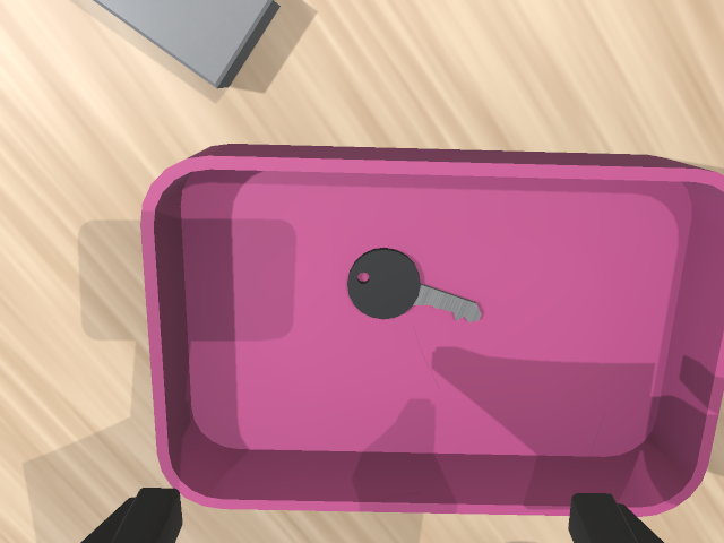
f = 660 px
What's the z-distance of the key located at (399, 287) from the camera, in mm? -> 213 mm
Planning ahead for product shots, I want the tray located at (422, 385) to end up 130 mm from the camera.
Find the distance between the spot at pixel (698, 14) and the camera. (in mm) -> 195 mm
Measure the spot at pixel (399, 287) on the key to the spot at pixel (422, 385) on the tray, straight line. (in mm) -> 38 mm
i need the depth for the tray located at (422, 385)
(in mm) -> 227 mm
